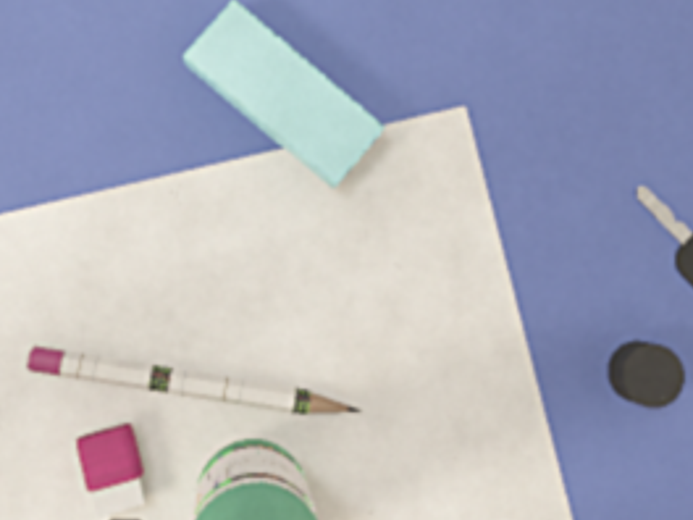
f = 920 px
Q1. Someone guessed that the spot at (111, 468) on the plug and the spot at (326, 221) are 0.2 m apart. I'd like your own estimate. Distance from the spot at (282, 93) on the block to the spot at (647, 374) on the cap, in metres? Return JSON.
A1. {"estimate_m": 0.193}

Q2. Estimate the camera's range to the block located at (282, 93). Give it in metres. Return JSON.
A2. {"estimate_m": 0.375}

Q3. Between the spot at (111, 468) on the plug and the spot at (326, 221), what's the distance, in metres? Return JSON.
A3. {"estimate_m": 0.133}

